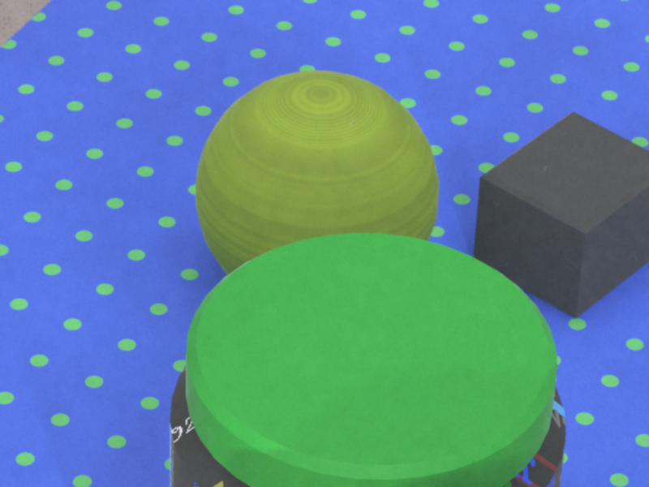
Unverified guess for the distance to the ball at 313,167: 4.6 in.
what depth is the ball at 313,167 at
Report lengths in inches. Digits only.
29.8

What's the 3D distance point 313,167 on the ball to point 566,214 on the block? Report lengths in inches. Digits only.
3

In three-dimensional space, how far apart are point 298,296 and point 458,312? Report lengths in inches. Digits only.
1.3

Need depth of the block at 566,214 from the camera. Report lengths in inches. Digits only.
31

